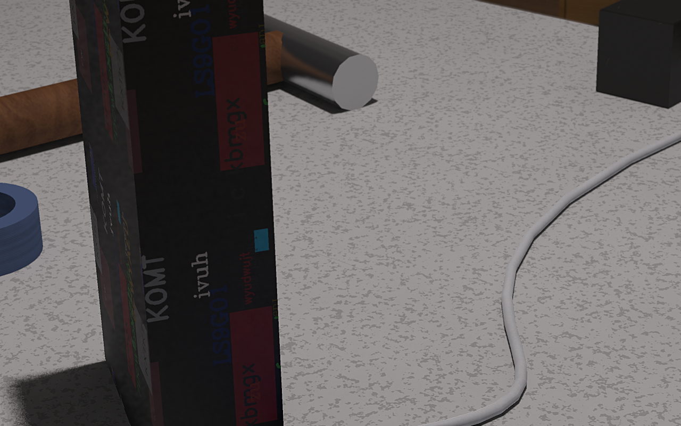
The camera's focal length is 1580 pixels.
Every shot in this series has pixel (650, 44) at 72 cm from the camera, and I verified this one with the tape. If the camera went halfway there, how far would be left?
36 cm

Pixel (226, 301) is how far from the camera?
42.5 cm

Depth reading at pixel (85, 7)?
44.2 cm

